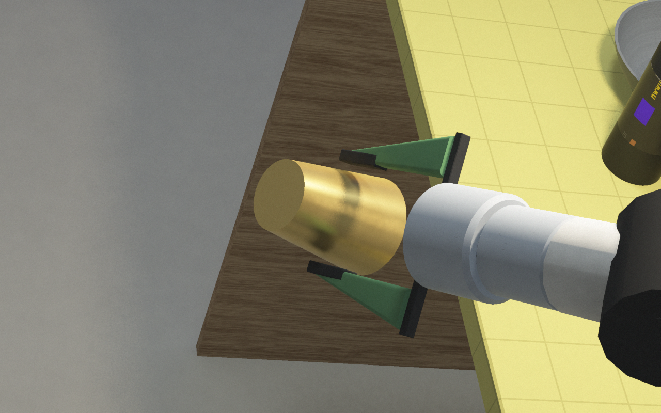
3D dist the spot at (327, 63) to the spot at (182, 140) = 76.2 centimeters
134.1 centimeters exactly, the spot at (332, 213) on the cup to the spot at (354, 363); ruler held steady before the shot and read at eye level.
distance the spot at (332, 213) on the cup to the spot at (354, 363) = 134.1 centimeters
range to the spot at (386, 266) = 214.8 centimeters
